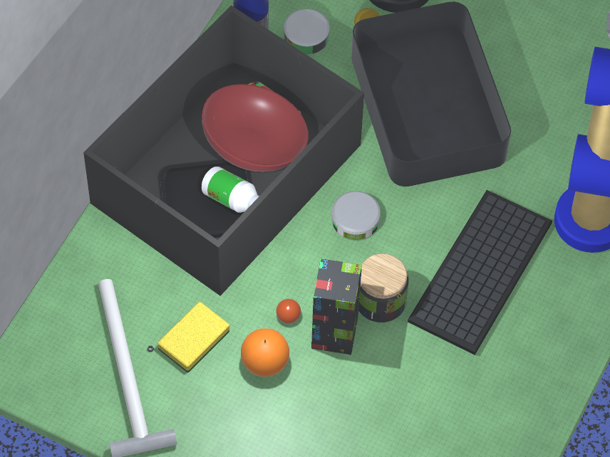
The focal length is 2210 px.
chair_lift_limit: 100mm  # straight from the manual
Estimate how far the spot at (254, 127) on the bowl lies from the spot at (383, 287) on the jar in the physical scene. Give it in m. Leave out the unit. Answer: 0.4
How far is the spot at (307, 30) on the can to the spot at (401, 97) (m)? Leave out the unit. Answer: 0.22
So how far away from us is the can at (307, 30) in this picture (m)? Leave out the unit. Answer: 4.09
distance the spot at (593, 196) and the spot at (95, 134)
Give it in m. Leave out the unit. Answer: 1.4
